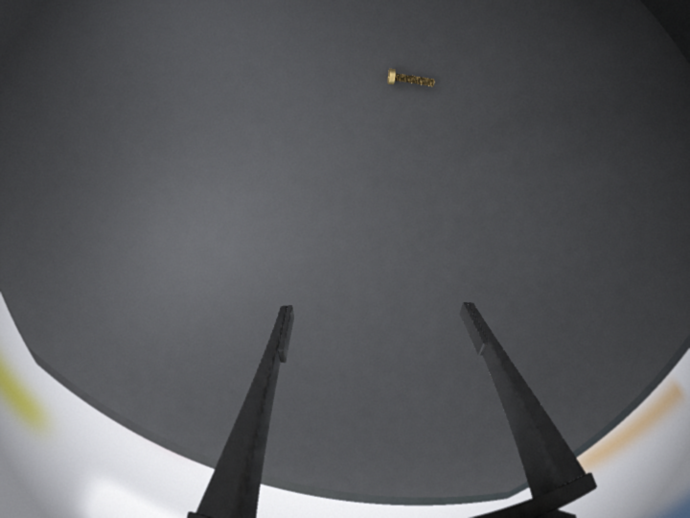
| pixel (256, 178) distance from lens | 214 millimetres |
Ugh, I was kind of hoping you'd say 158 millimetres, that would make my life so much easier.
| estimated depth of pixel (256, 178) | 214 millimetres |
